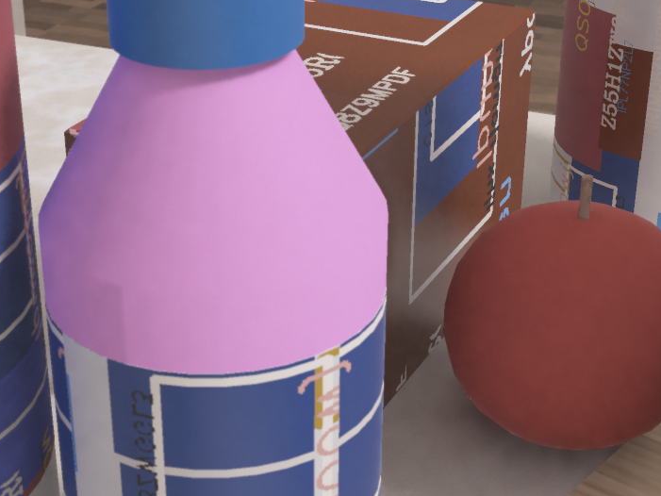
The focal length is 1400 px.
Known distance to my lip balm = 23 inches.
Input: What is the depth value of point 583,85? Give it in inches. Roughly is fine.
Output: 16
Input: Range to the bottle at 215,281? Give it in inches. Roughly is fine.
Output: 8
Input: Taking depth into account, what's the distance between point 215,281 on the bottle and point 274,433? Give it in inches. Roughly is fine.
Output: 1
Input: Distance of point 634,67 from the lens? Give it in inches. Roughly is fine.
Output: 15
